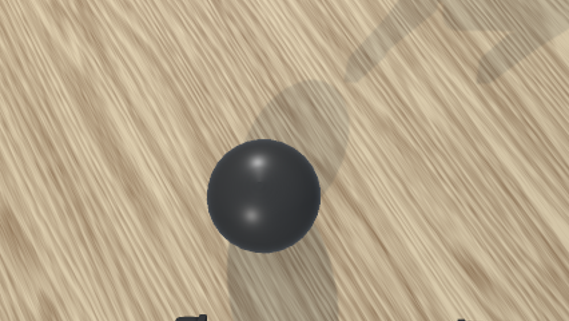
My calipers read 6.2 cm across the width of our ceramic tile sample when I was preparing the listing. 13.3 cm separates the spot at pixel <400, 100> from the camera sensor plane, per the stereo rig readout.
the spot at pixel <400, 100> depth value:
13.3 cm
